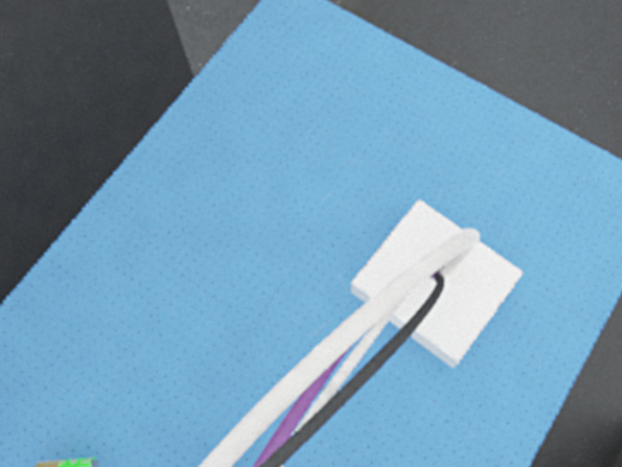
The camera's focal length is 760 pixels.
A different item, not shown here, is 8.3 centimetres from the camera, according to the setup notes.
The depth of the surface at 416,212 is 75.7 centimetres.
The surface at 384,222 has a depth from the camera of 79.4 centimetres.
